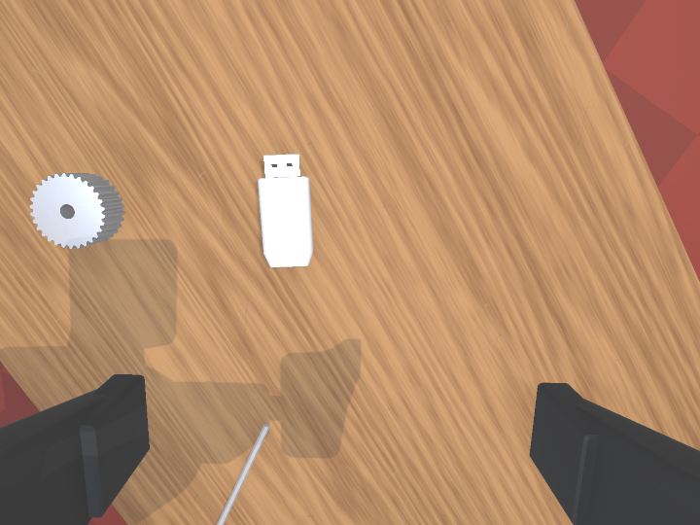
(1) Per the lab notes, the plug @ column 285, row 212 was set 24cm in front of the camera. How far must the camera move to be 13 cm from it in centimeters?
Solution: 11
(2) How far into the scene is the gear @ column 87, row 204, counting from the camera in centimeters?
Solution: 22.9
